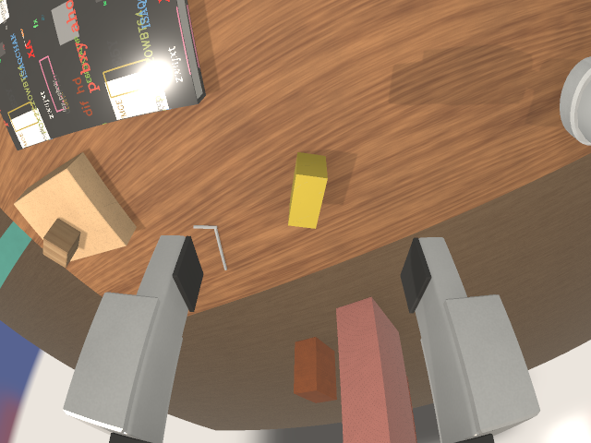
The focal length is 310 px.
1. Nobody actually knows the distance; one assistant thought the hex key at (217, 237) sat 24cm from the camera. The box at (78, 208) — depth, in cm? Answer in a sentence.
The box at (78, 208) has a depth from the camera of 26.5 cm.
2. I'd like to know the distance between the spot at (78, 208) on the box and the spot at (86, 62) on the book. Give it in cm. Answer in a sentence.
In the real scene, the spot at (78, 208) on the box and the spot at (86, 62) on the book are separated by 15 cm, point to point.
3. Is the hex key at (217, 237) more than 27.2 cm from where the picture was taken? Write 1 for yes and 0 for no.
1
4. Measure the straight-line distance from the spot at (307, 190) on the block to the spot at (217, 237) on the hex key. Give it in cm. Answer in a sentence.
Going straight from the spot at (307, 190) on the block to the spot at (217, 237) on the hex key covers 13.1 cm.
